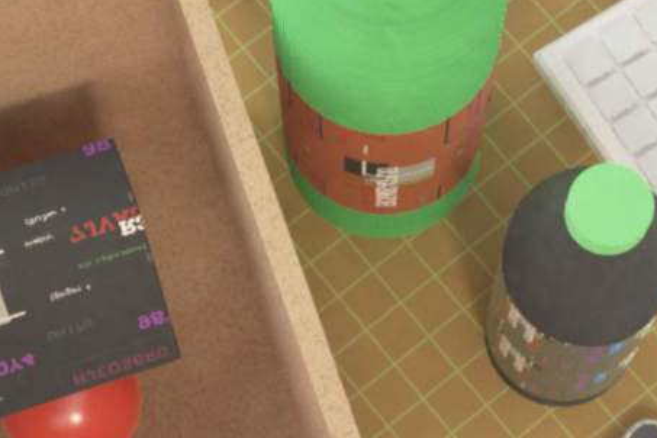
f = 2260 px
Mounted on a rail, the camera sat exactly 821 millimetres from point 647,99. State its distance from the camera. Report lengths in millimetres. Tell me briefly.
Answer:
The depth of point 647,99 is 821 millimetres.
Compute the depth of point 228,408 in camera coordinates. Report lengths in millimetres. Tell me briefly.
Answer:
Point 228,408 is at a depth of 802 millimetres.
